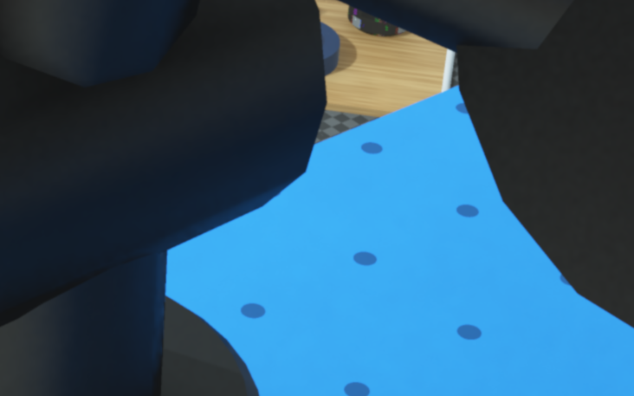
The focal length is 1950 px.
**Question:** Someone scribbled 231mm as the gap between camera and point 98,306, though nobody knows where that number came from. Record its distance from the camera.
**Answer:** 441mm.

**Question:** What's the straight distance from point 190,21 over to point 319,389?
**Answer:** 178mm.

